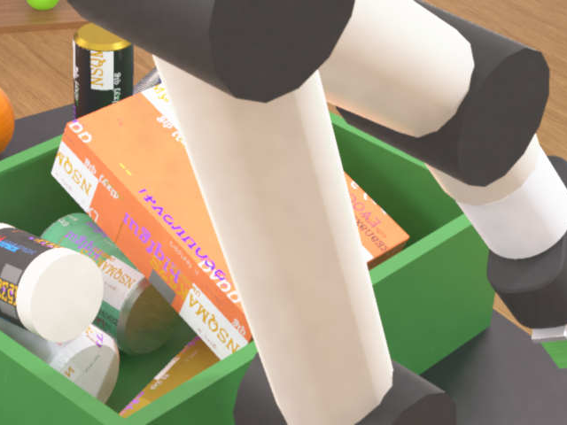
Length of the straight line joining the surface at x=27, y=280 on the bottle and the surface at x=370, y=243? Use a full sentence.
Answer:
The straight-line distance between the surface at x=27, y=280 on the bottle and the surface at x=370, y=243 is 26.7 cm.
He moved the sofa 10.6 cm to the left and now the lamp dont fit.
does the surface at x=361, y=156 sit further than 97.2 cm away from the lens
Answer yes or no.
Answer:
Yes
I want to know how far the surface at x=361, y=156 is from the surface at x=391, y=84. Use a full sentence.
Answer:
Between the surface at x=361, y=156 and the surface at x=391, y=84, the distance is 52.7 cm.
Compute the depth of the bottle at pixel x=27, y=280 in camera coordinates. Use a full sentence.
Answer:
The bottle at pixel x=27, y=280 is at a depth of 98.7 cm.
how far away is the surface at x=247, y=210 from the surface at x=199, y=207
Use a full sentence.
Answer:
The segment joining the surface at x=199, y=207 and the surface at x=247, y=210 has a length of 44.2 cm.
